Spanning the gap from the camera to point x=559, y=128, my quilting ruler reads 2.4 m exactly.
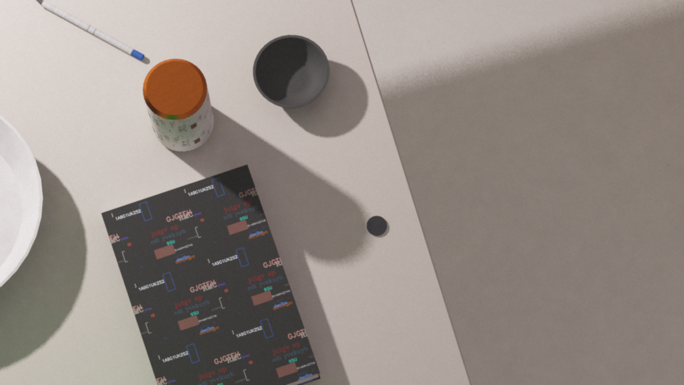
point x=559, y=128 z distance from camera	2.4 m
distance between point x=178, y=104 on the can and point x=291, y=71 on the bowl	0.13 m
